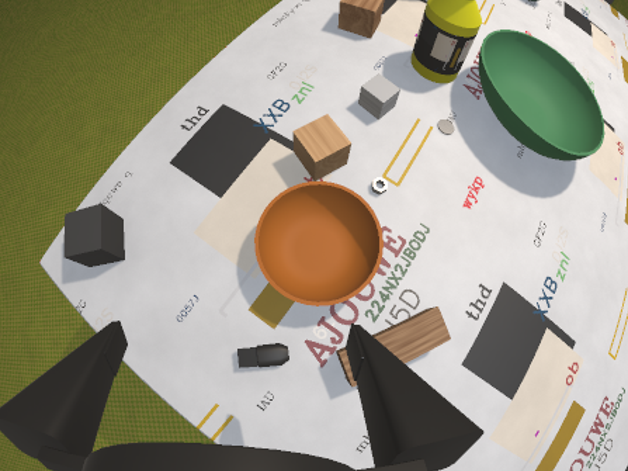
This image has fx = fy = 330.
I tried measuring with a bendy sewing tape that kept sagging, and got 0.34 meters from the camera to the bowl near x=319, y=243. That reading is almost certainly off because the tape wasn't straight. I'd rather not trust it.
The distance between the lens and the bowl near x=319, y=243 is 0.274 meters.
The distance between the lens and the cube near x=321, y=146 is 0.265 meters.
